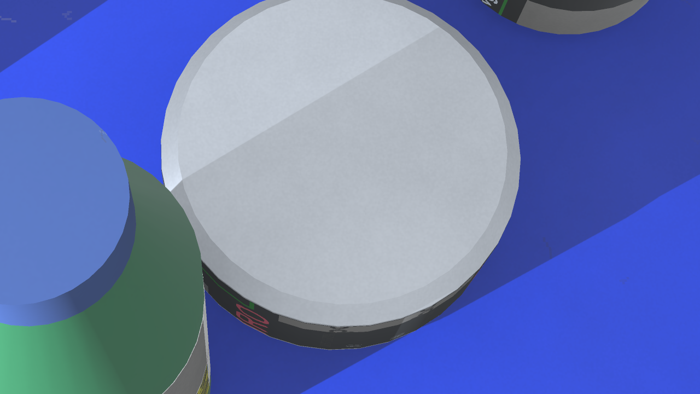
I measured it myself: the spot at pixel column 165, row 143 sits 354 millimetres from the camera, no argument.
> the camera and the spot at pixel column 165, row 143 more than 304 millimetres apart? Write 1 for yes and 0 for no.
1
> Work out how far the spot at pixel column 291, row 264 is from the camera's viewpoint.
Around 343 millimetres
